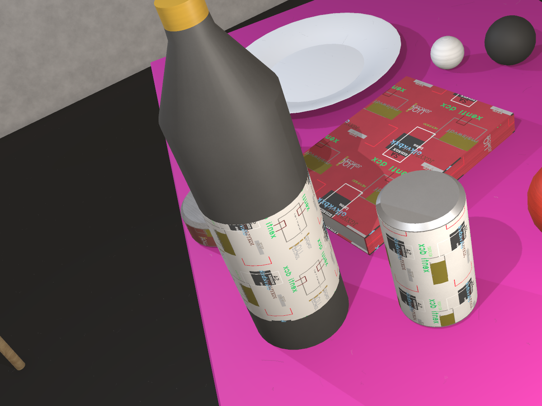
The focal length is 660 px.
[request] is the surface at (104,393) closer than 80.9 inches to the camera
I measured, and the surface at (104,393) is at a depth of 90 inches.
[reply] No
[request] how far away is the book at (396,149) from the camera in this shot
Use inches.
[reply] 34.4
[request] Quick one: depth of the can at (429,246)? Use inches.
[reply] 23.8
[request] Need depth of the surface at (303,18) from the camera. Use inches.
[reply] 50.8
